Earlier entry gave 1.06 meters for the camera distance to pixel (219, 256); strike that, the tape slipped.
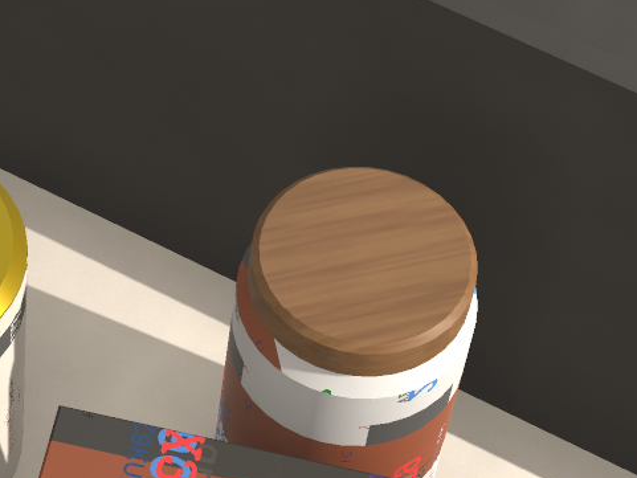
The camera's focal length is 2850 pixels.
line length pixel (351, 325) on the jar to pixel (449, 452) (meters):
0.15
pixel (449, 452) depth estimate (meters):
0.89
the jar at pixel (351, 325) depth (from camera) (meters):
0.75
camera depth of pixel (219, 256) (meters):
0.91
